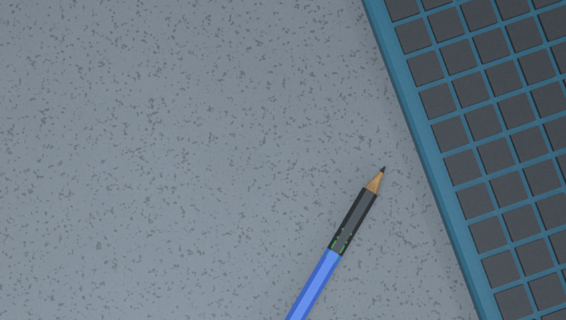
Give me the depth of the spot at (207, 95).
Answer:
Around 0.474m.
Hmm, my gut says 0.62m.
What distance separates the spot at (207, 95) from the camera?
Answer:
Around 0.474m.
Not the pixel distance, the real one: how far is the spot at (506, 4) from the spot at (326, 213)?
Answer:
Around 0.15m.
